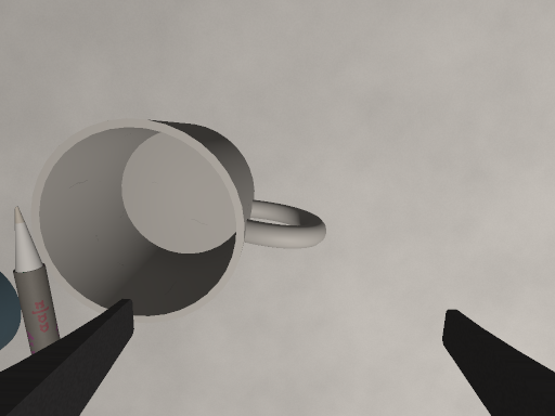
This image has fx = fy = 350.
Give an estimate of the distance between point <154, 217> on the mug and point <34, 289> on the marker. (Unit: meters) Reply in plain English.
Straight line: 0.08 meters.
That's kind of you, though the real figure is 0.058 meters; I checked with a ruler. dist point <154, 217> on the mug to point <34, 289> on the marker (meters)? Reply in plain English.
It's 0.058 meters, as stated.
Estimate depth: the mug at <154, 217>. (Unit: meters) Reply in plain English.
The depth is 0.148 meters.
